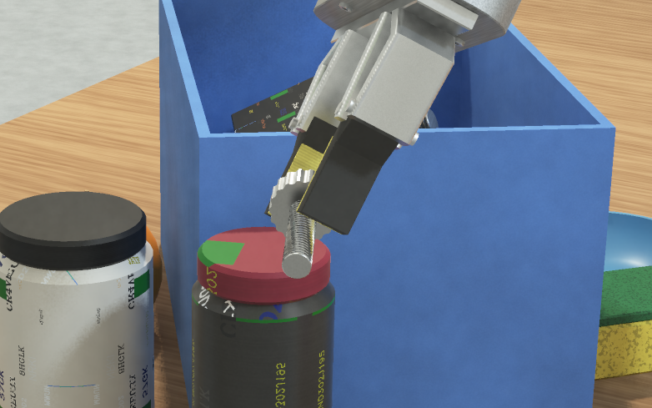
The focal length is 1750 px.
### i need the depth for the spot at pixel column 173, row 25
About 100 cm.

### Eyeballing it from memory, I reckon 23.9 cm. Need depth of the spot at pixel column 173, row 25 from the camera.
About 100 cm.

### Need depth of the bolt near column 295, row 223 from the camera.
About 58.7 cm.

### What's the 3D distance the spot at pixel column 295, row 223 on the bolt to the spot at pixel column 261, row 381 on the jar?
About 19.1 cm.

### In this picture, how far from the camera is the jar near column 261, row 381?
About 76.4 cm.

